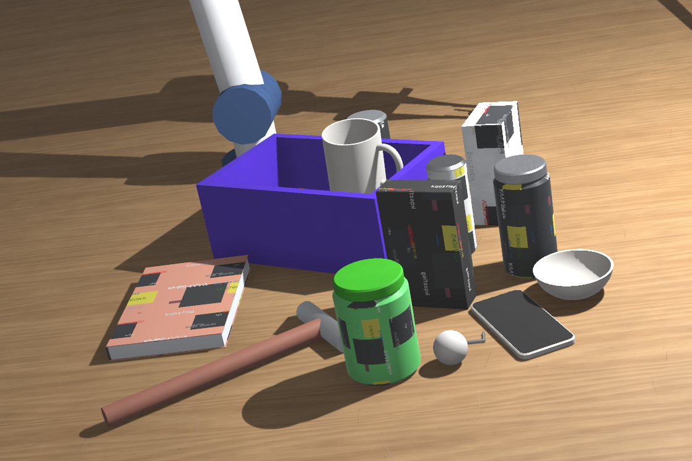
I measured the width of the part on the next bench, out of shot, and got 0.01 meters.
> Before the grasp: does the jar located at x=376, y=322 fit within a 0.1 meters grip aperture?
Yes
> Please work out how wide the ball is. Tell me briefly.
The width of the ball is 0.04 meters.
